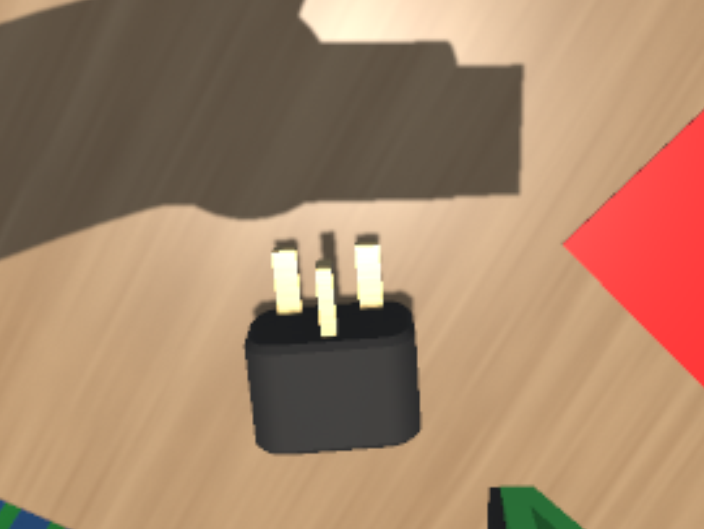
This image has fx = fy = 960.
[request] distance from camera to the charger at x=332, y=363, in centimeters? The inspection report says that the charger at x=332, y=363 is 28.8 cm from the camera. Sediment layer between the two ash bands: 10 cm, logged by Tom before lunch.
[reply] 28.8 cm
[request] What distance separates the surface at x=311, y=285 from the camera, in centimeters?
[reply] ~32.2 cm
